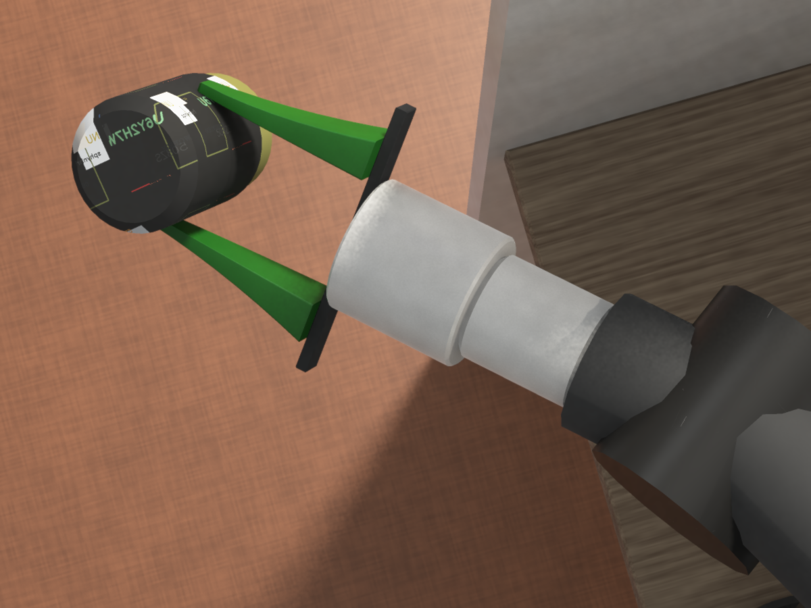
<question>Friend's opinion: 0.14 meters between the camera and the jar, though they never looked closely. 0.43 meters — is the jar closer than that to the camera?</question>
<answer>nope</answer>
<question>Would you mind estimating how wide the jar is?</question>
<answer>roughly 0.06 meters</answer>
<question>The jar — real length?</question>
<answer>It comes to about 0.09 meters.</answer>
